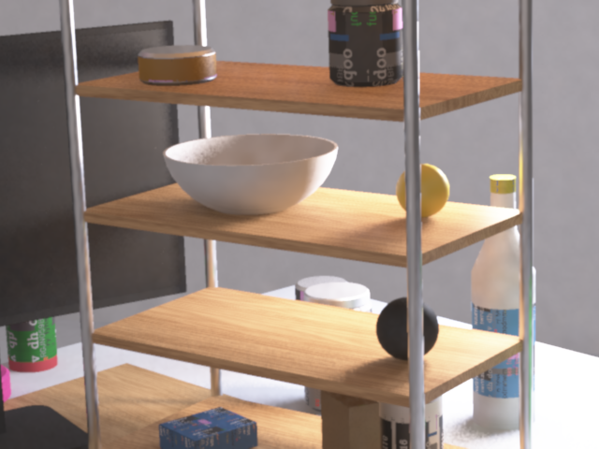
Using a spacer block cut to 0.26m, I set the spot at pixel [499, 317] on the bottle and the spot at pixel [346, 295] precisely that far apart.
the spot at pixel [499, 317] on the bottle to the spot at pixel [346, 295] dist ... 0.26m
